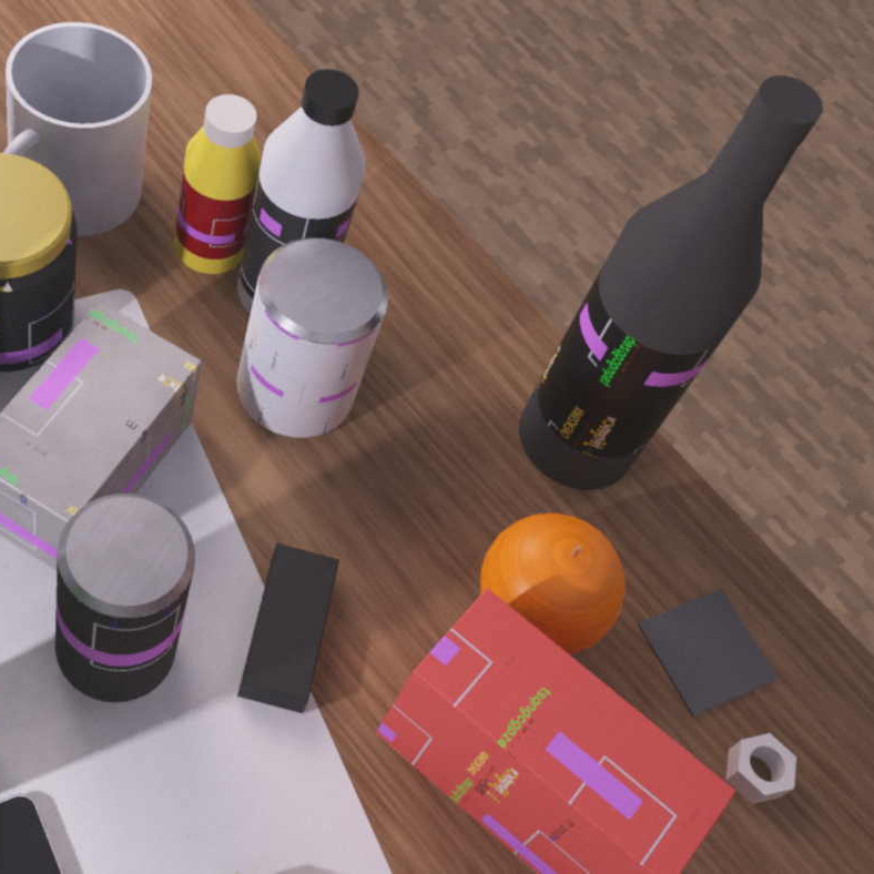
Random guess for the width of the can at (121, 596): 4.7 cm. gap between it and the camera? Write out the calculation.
Physical size ≈ 6.2 cm
Endpoints: (57, 596), (186, 600)
Size in the image = √((186 − 57)² + (600 − 596)²) = 129 px
Focal length ≈ 1410 px
Depth = focal length × physical size / size in the image = 1410 × 6.2 / 129 = 67.8 cm
